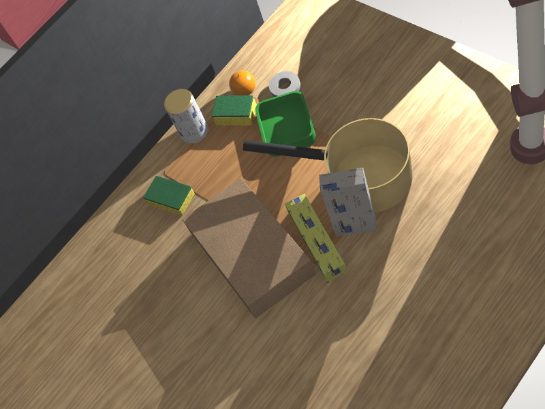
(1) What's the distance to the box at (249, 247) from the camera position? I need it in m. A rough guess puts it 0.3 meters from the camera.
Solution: 1.72 meters
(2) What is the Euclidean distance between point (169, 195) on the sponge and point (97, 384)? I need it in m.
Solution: 0.42 meters
